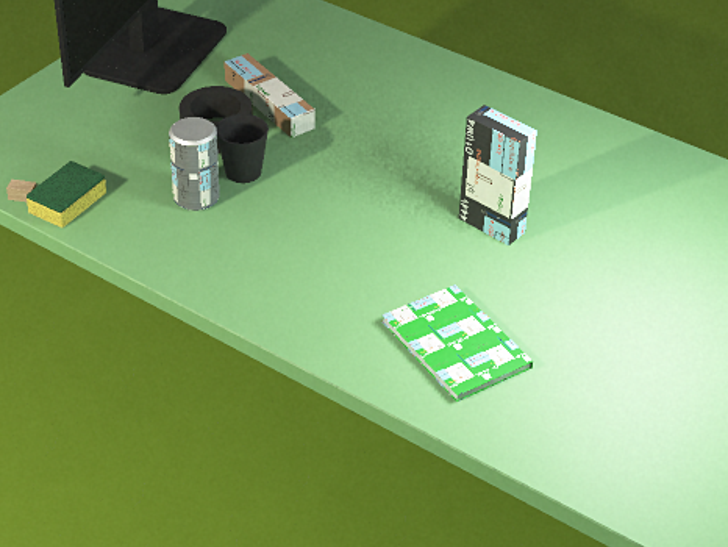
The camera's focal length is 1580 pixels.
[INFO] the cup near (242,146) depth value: 2.23 metres
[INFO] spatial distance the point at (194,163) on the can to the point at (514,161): 0.44 metres
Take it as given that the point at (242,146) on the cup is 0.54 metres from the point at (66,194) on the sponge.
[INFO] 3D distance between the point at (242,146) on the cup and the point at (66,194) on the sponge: 0.54 metres
